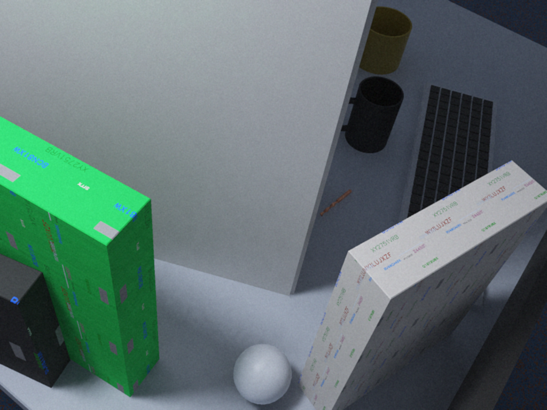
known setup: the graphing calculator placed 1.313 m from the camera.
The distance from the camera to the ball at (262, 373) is 0.681 m.
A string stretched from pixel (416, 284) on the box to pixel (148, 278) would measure 0.246 m.
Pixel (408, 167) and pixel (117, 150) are 0.492 m apart.
